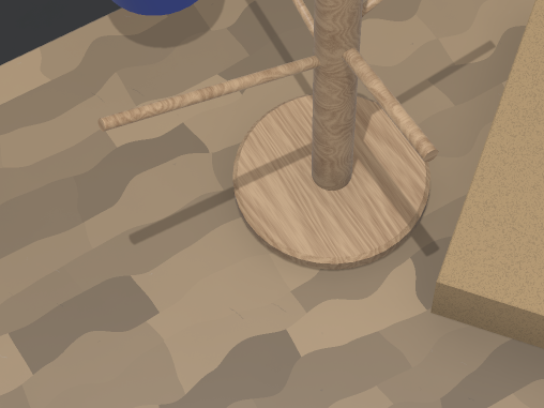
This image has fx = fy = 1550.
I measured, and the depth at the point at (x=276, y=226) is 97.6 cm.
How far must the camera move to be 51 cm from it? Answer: That would be 46.6 cm.
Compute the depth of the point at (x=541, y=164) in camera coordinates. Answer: The depth is 95.9 cm.
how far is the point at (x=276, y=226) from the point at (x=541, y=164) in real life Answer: It comes to 16.9 cm.
